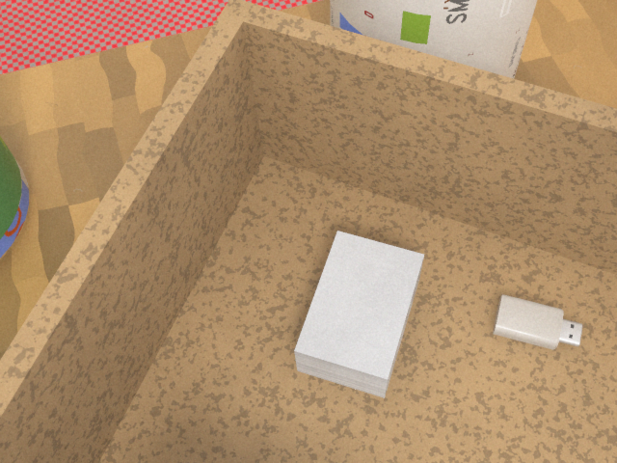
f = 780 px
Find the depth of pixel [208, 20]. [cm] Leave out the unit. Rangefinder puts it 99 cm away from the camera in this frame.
99
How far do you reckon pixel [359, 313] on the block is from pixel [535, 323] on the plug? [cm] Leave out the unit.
4.5
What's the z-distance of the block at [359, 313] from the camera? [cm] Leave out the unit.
18.7
